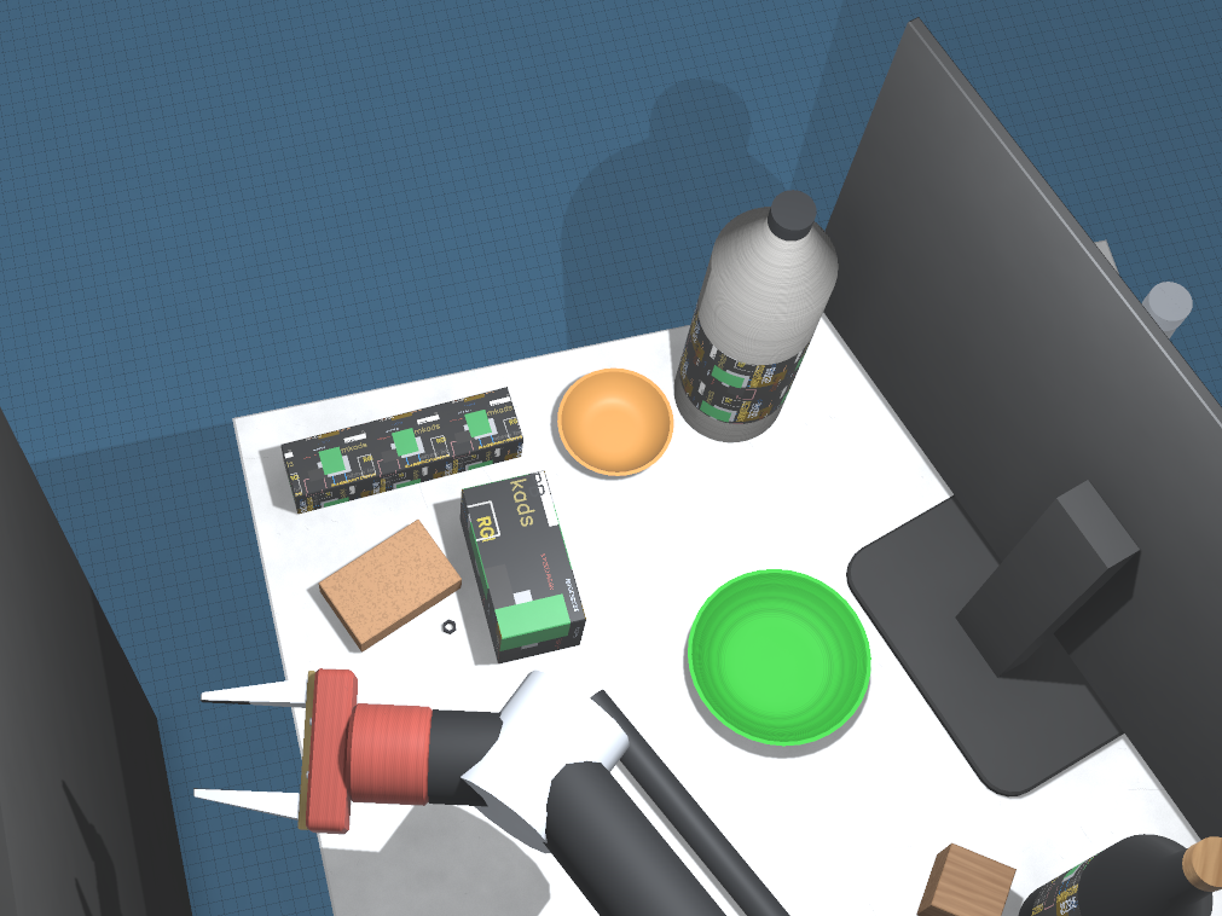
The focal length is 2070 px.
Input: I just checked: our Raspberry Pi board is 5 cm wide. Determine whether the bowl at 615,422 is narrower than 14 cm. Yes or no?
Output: Yes.
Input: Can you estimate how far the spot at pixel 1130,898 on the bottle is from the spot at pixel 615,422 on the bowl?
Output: Approx. 54 cm.
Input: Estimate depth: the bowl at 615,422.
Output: Approx. 165 cm.
